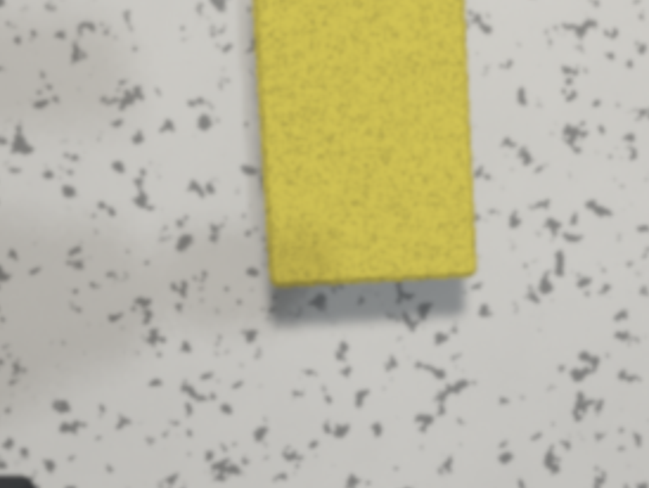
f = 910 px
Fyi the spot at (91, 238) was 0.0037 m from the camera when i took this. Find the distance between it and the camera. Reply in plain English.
Roughly 0.317 m. The 0.0037 m figure must have the wrong number or unit.
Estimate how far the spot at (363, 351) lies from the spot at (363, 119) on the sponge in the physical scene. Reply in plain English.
They're about 0.081 m apart.
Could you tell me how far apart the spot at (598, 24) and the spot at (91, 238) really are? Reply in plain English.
My estimate is 0.19 m.
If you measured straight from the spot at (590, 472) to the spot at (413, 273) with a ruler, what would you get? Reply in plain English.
It's about 0.105 m.
